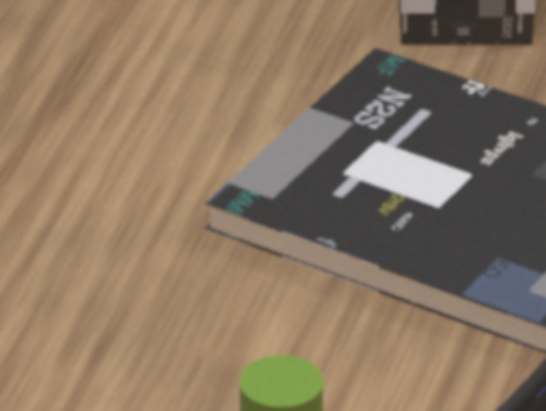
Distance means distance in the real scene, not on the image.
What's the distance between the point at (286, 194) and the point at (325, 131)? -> I get 0.05 m.
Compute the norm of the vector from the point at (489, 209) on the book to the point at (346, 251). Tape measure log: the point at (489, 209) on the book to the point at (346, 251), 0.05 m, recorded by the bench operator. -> It comes to 0.05 m.
